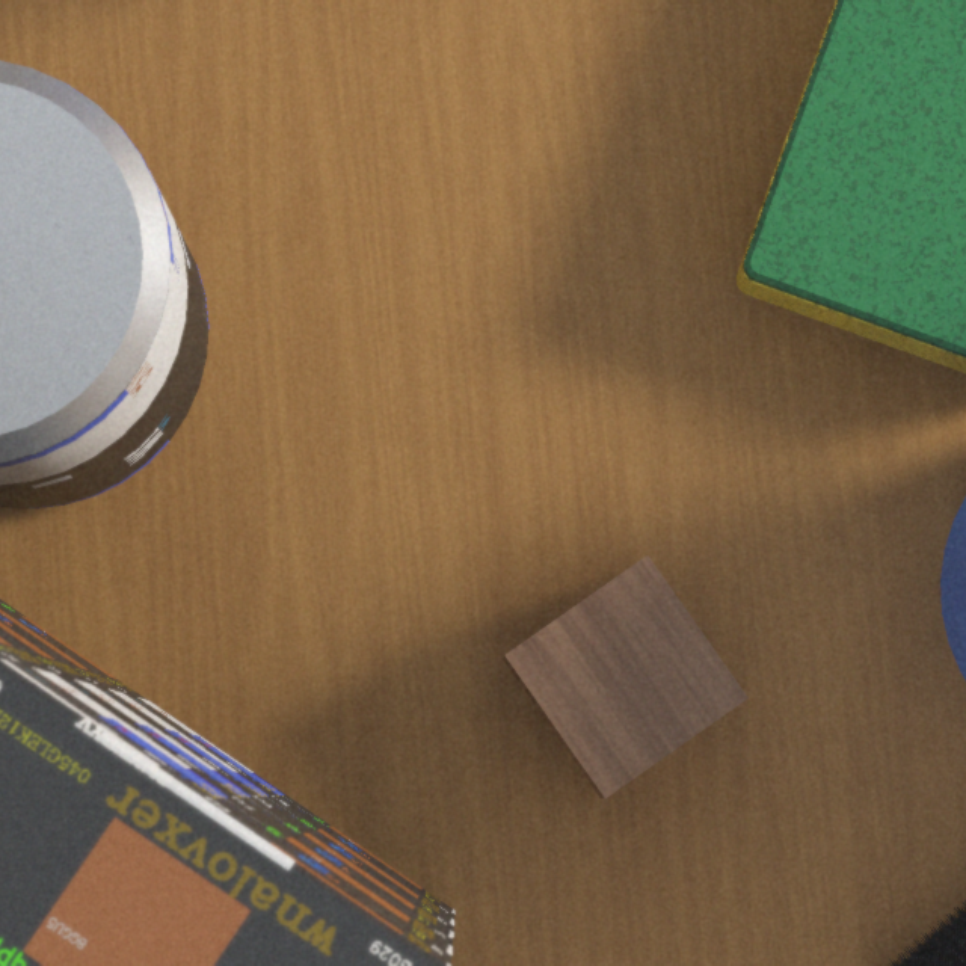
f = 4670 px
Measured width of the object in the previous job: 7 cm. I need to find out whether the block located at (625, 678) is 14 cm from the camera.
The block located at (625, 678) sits 83 cm from the camera.
